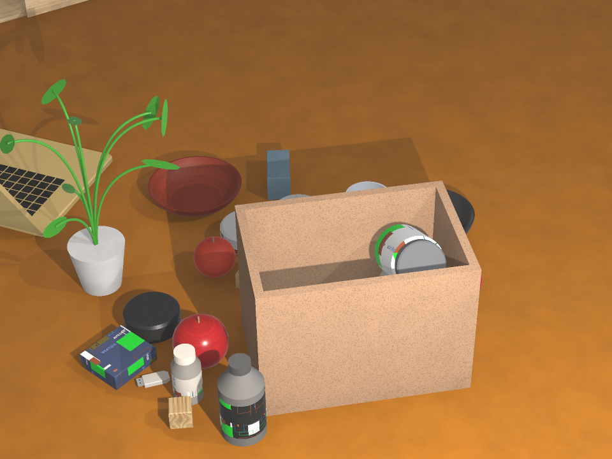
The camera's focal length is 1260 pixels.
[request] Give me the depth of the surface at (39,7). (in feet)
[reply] 8.7
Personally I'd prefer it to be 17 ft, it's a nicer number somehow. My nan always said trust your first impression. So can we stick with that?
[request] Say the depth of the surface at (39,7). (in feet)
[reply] 8.7
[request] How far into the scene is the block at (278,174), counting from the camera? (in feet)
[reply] 7
